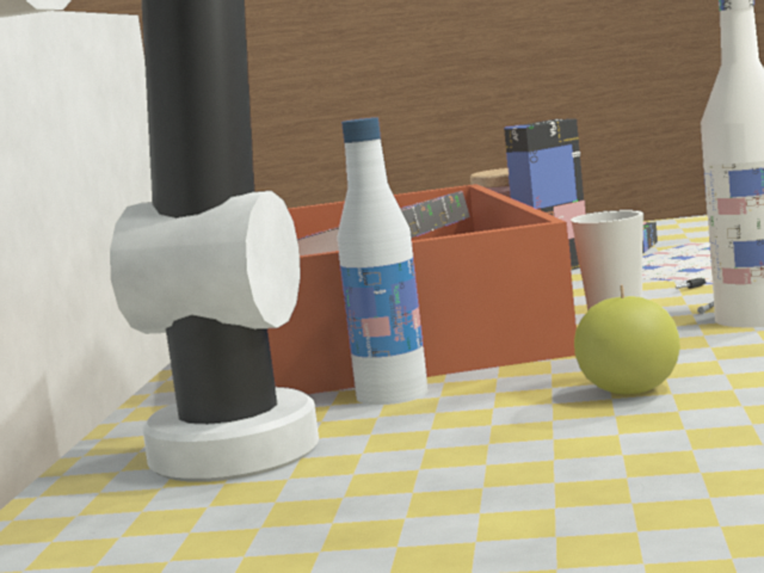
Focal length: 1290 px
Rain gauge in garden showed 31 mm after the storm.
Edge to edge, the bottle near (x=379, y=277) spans 59 mm.
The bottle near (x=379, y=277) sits 1036 mm from the camera.
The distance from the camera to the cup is 1163 mm.
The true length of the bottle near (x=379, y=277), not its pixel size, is 230 mm.
